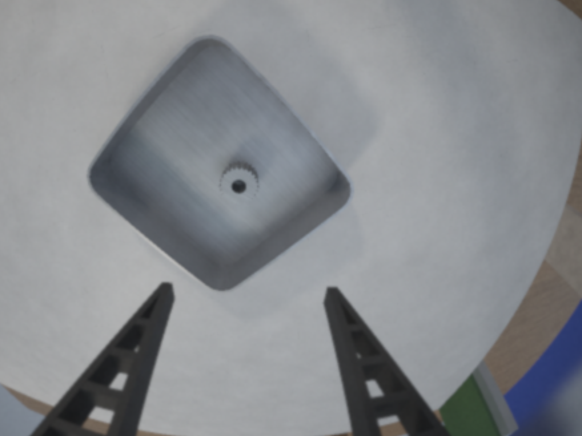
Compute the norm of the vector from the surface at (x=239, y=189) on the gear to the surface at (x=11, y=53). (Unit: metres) 0.334 metres
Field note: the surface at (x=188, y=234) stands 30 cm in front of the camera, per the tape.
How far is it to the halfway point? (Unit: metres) 0.15 metres
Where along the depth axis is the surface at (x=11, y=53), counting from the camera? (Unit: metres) 0.163 metres
